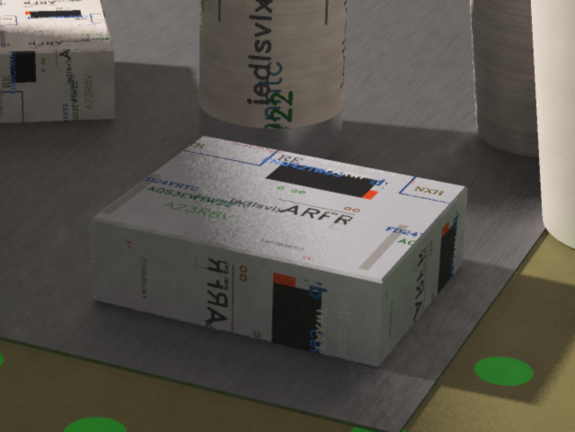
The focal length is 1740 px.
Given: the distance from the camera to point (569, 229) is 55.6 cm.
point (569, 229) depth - 55.6 cm.
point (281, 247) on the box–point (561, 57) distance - 11 cm.
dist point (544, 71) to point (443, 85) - 15.3 cm.
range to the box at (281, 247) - 48.9 cm.
